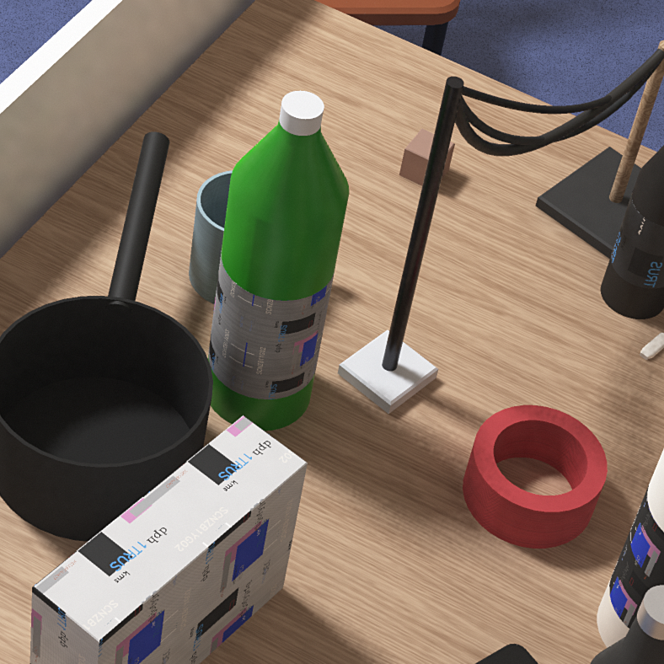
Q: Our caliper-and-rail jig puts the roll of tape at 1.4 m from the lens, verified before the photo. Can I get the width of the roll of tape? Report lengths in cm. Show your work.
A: Distance from the camera: about 140.0 cm (given)
Endpoints: (469, 457), (599, 496)
Apparent size = sqrt((599 - 469)^2 + (496 - 457)^2) = 136 px
Focal length: about 1920 px
Real size = distance from the camera * apparent size / focal length = 140.0 * 136 / 1920 = 9.9 cm
